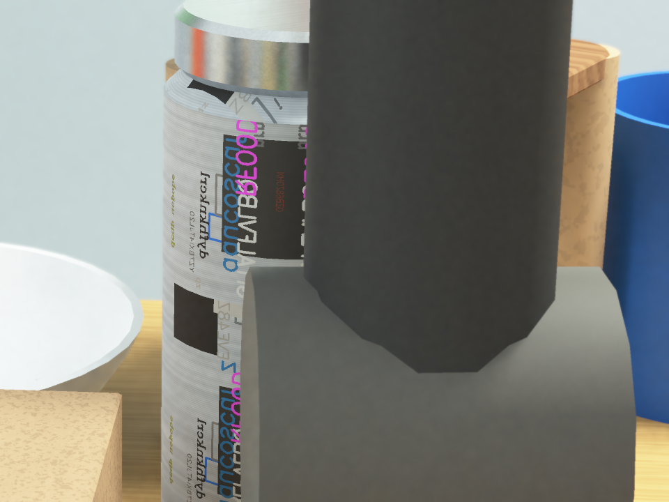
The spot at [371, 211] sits 345 mm from the camera.
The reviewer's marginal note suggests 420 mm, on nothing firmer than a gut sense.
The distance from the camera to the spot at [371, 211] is 345 mm.
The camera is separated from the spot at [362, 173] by 344 mm.
